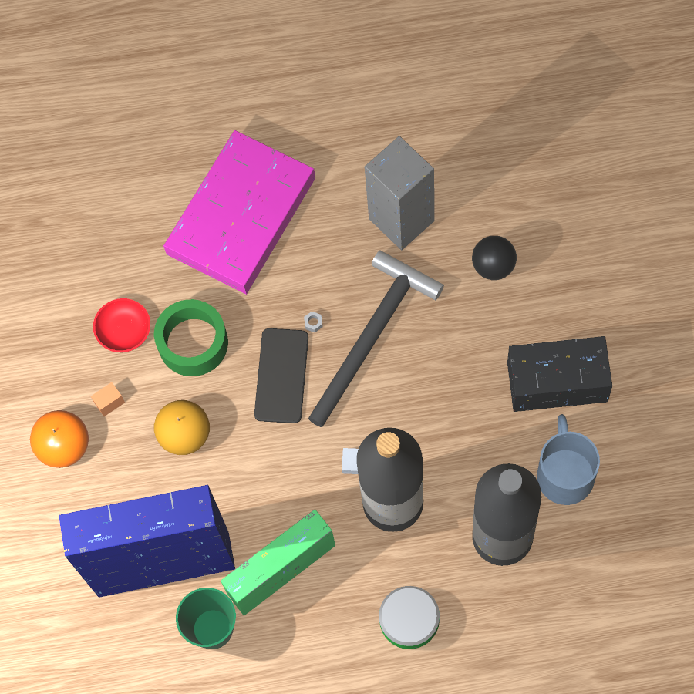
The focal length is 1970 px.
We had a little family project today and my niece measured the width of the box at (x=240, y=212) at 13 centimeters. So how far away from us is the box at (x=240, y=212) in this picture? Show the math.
Actual size ≈ 13.0 cm (as stated)
Endpoints: (199, 187), (281, 236)
Size in pixels = √((281 - 199)² + (236 - 187)²) = 96 px
Depth = focal length · actual size / size in pixels = 1970 · 13.0 / 96 = 266.8 cm
